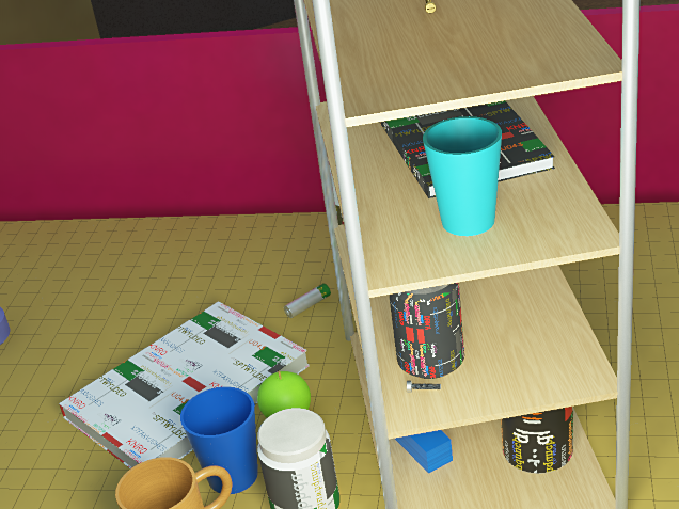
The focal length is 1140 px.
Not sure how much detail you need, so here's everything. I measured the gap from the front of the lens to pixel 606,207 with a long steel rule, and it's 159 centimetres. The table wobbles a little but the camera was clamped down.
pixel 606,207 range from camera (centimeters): 159
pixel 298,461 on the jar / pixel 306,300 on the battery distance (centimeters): 38.6
